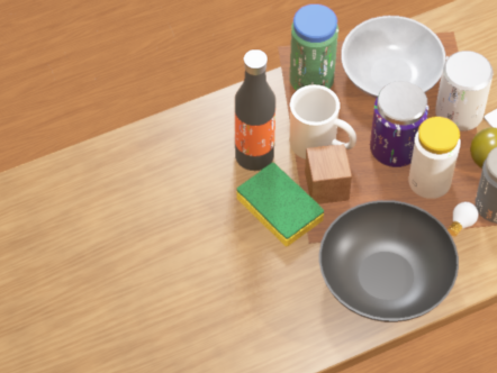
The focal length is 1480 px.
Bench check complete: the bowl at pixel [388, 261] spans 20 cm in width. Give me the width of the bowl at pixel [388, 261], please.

20 cm

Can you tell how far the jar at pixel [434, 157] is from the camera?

214 cm

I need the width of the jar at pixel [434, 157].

6 cm

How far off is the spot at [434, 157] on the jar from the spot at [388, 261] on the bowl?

17 cm

